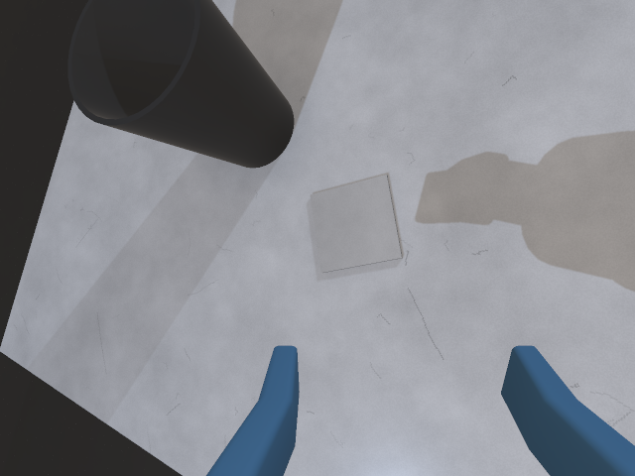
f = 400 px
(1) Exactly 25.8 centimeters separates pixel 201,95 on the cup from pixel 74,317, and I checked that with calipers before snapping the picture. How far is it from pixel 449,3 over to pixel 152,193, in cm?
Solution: 25.5
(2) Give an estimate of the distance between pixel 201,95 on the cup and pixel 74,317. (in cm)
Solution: 25.8
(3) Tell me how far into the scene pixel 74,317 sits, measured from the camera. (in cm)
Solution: 34.5
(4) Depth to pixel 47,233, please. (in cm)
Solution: 37.4
